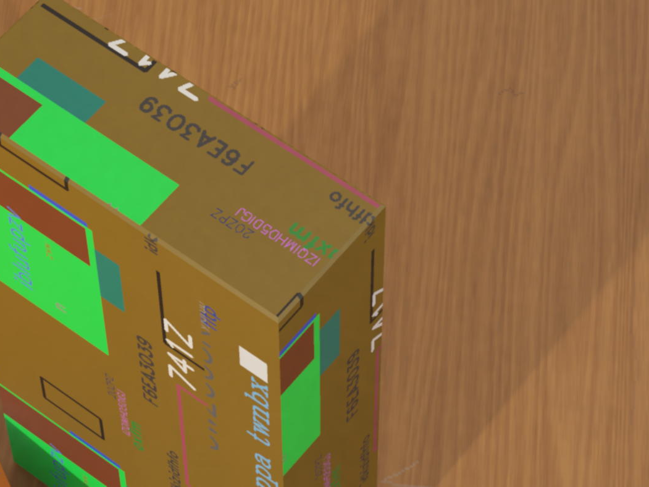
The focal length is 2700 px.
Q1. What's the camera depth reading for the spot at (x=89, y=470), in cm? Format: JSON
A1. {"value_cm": 72.2}

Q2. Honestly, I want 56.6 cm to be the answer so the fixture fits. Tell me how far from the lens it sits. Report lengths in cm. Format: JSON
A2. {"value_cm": 72.2}

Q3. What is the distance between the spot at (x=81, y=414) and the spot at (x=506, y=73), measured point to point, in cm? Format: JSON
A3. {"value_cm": 20.4}

